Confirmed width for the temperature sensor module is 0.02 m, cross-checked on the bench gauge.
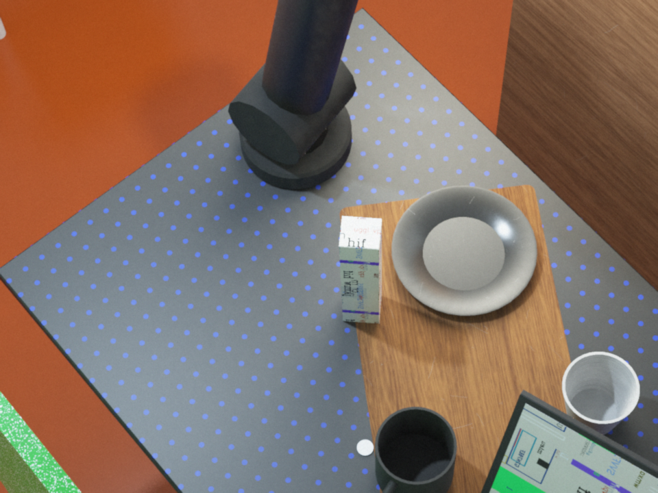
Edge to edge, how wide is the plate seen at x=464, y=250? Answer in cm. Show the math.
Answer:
Distance ≈ 194.8 cm
Opposite edges: (392, 250), (537, 250)
Size in pixels = 537 - 392 = 145 px
Focal length ≈ 1600 px
Actual size = distance × size in pixels / focal length = 194.8 × 145 / 1600 = 17.7 cm
